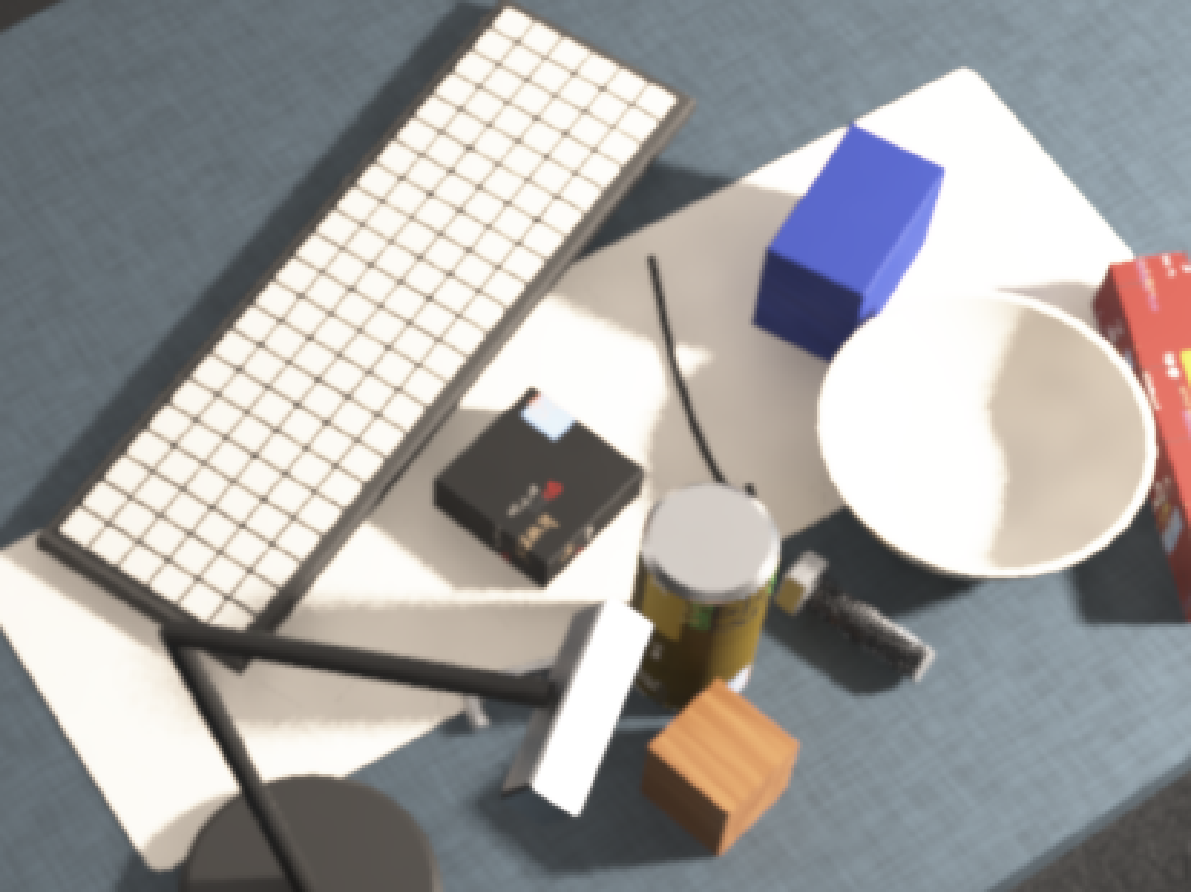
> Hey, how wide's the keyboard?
Width-wise, the keyboard comes in at 0.4 feet.
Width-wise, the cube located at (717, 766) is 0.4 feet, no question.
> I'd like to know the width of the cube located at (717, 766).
The span of the cube located at (717, 766) from edge to edge is 0.4 feet.
